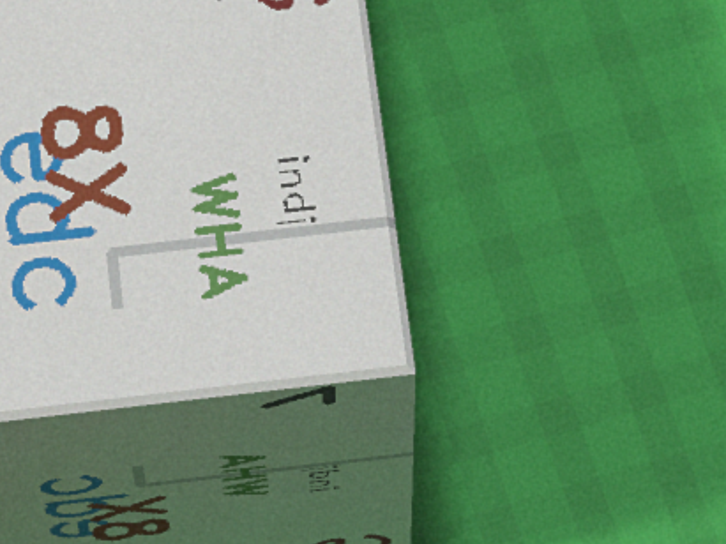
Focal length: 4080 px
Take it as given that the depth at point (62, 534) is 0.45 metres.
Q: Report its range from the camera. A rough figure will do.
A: 0.45 metres
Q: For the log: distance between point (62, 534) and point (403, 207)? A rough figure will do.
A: around 0.07 metres
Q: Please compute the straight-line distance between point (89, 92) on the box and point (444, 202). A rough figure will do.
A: around 0.08 metres
